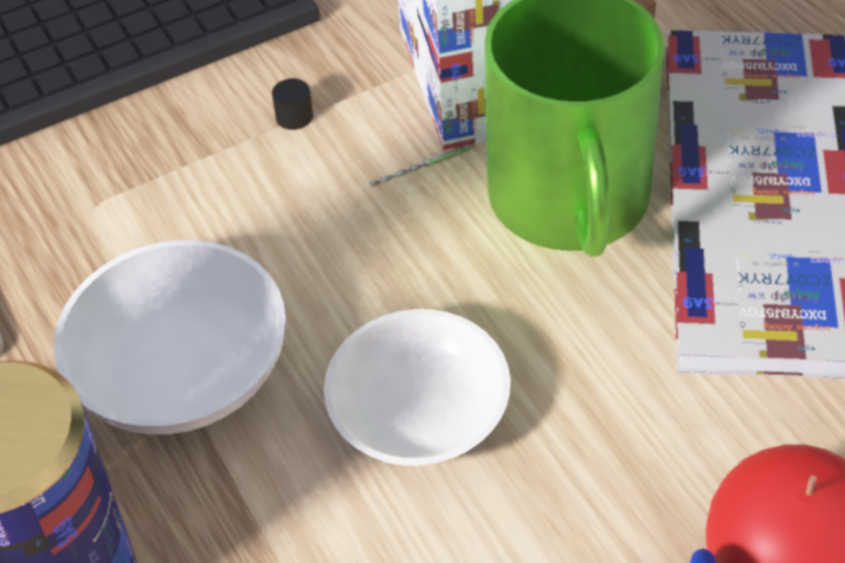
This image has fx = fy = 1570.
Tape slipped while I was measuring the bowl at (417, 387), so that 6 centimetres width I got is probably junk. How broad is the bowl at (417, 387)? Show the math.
Depth ≈ 70.0 cm
Edges: (324, 387), (509, 387)
Span in the image = 509 - 324 = 185 px
Actual span = depth · span in the image / focal length = 70.0 · 185 / 1570 = 8.2 cm
